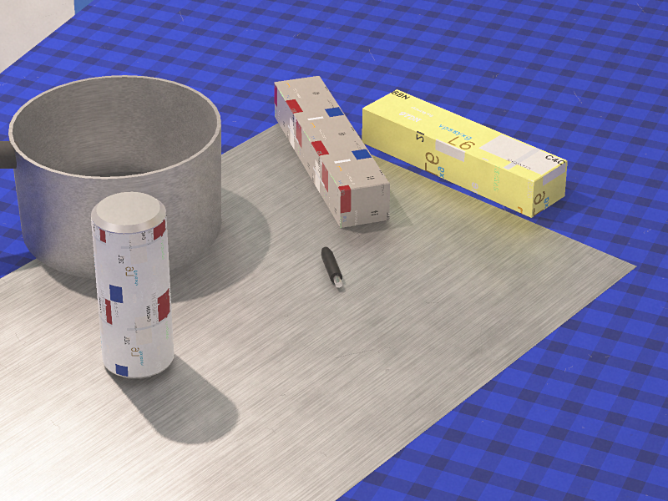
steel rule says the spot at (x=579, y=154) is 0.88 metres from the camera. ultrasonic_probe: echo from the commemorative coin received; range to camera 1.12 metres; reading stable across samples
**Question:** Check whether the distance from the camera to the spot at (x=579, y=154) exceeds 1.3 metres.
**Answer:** no

